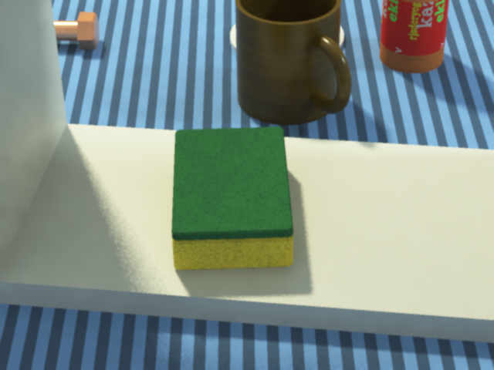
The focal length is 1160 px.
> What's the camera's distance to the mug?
I'd estimate 30.8 in.
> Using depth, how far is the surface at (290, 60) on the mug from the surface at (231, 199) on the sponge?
That's roughly 5.9 in.
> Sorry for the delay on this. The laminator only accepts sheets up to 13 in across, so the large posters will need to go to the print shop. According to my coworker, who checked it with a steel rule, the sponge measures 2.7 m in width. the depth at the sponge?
It's about 26.4 in away.
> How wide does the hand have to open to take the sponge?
I think there's been a mix-up: it looks like 2.7 in, not 2.7 m.
